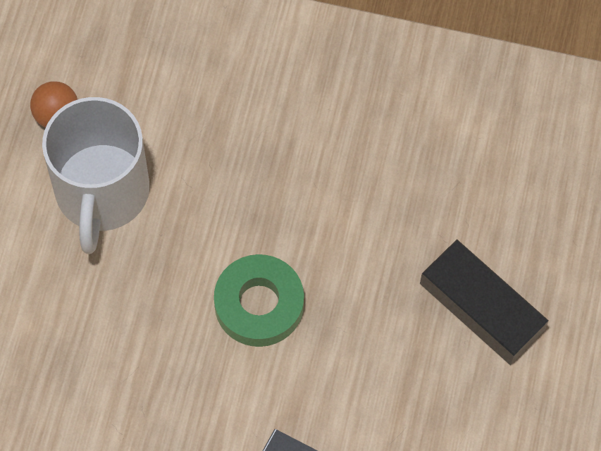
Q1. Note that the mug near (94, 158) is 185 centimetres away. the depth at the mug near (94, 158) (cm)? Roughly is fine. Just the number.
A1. 185

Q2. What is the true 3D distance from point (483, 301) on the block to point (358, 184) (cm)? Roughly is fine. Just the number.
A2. 18

